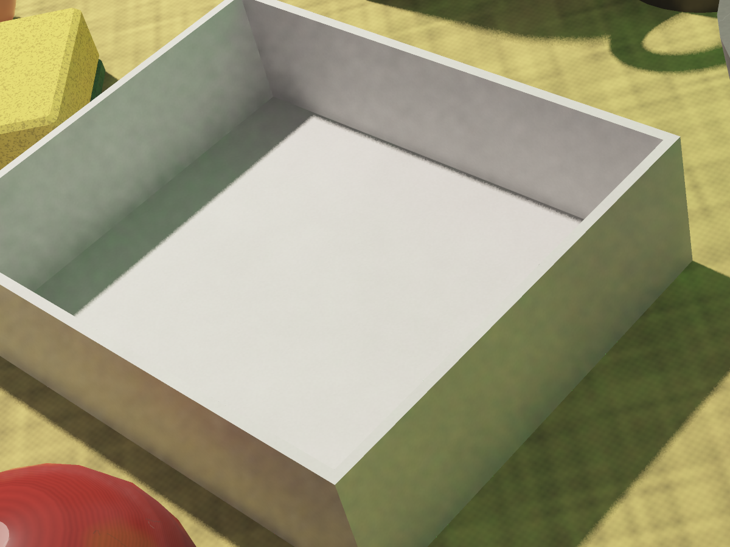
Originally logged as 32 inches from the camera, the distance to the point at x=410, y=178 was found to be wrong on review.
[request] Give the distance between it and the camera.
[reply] 18.5 inches
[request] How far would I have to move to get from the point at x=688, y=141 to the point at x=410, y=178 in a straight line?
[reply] 3.4 inches
